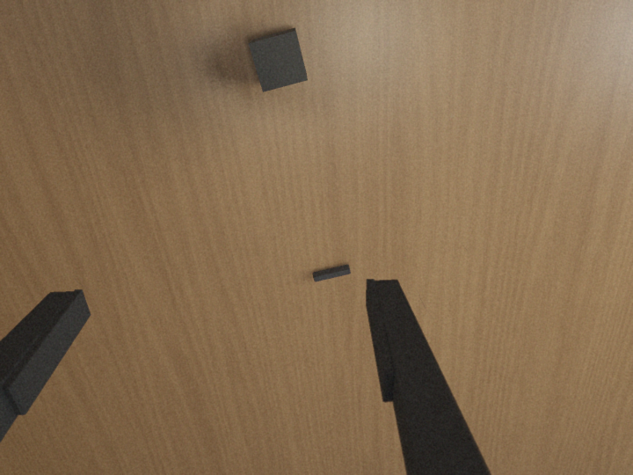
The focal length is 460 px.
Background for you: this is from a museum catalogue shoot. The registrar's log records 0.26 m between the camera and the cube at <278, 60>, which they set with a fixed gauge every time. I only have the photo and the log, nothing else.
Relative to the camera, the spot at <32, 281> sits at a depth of 0.352 m.
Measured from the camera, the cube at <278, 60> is 0.26 m away.
